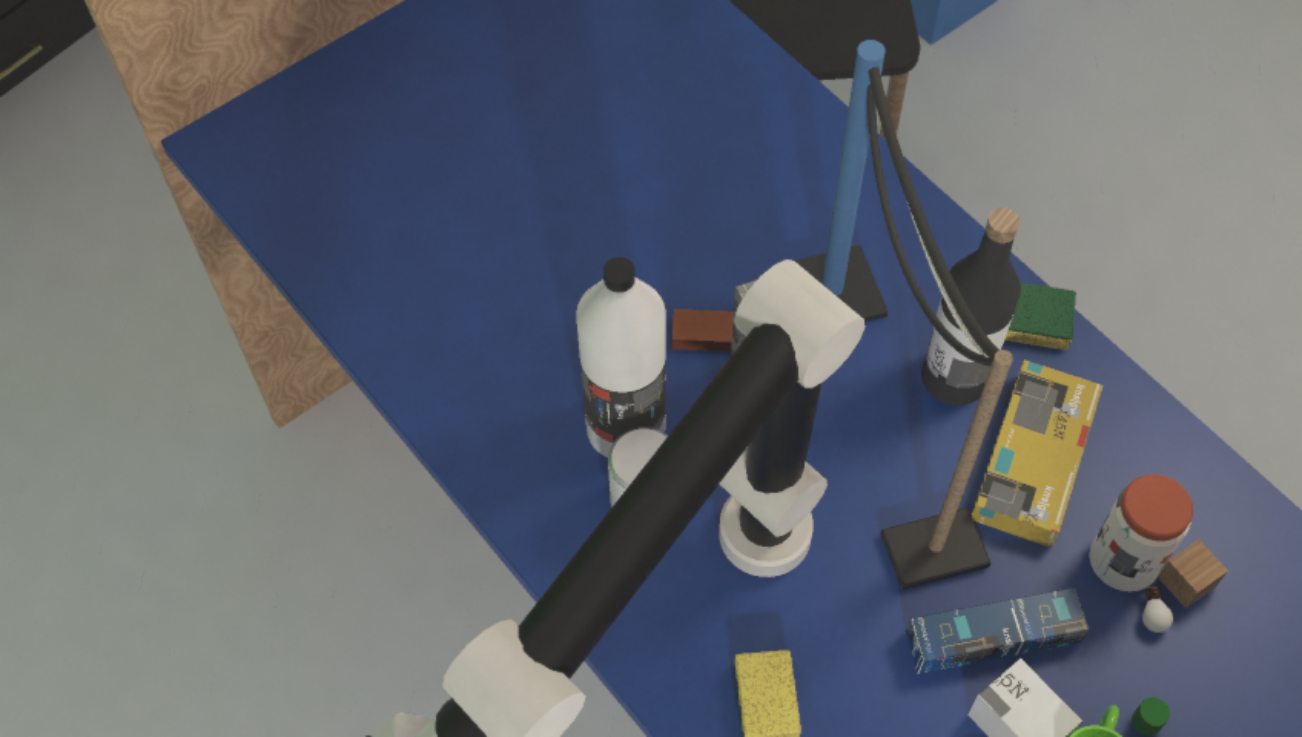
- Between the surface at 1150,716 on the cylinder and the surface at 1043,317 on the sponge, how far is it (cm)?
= 47
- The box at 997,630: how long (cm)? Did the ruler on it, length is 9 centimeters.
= 9
